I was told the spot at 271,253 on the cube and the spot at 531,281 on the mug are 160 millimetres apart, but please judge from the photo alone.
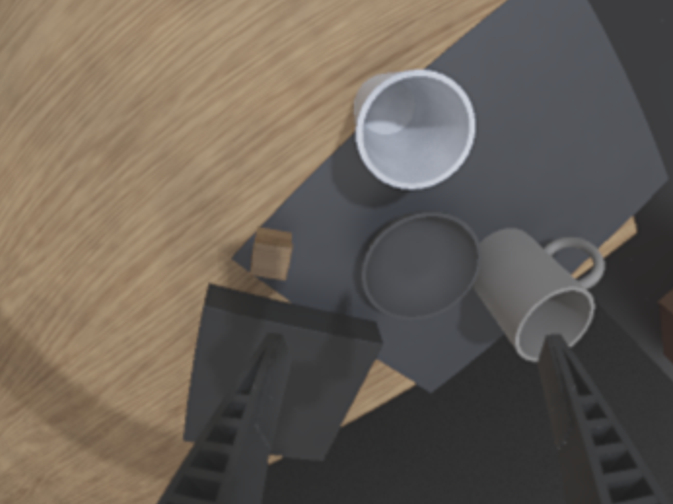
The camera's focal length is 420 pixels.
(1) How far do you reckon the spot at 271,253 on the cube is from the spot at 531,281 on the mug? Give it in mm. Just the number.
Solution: 201
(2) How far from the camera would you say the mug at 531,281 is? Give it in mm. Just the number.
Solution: 299
